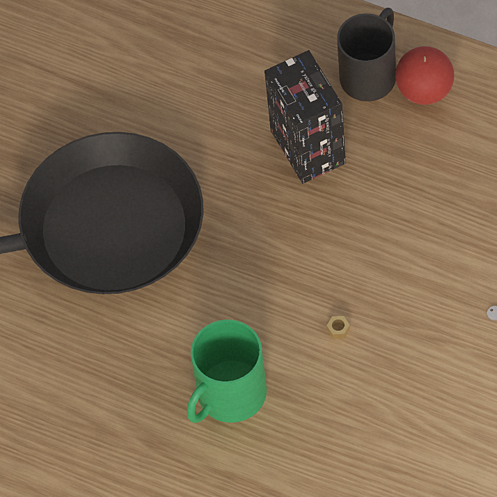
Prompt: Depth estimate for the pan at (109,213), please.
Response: 3.89 metres.

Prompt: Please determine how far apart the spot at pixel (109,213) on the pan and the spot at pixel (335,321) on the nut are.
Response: 0.34 metres.

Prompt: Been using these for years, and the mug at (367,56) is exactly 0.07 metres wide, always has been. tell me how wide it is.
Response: 0.07 metres.

